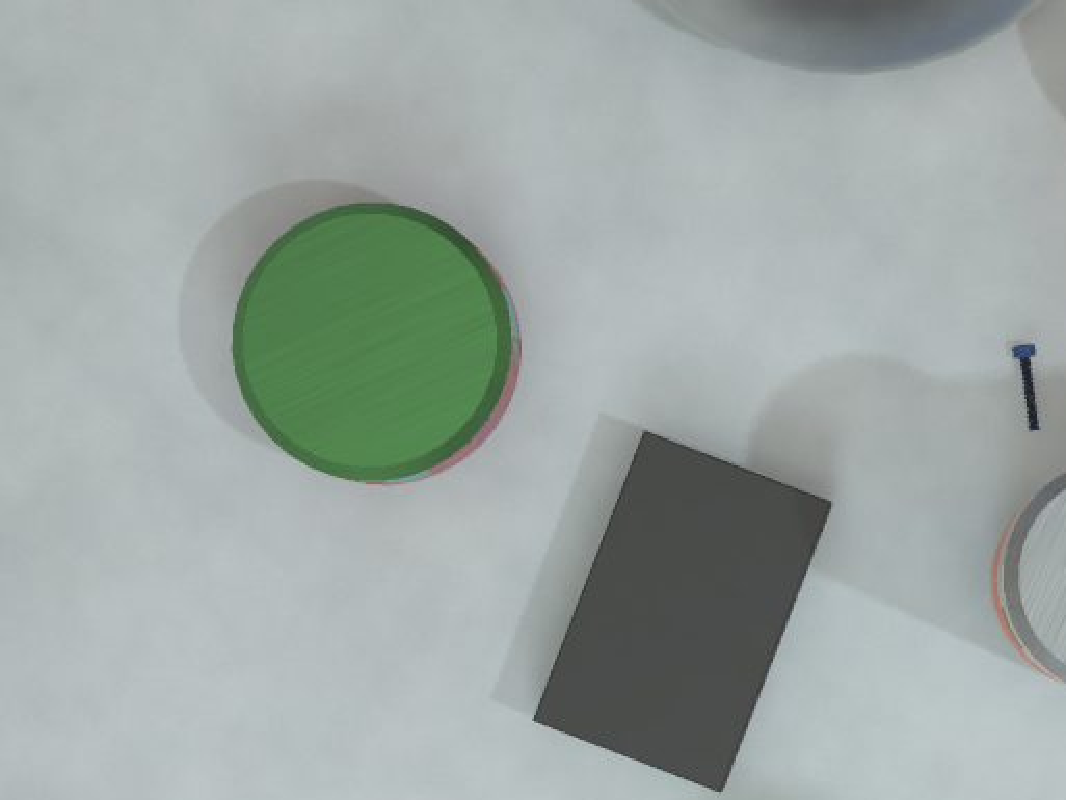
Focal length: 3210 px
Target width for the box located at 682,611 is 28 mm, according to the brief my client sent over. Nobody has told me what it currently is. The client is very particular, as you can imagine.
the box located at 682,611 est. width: 61 mm
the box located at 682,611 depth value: 979 mm
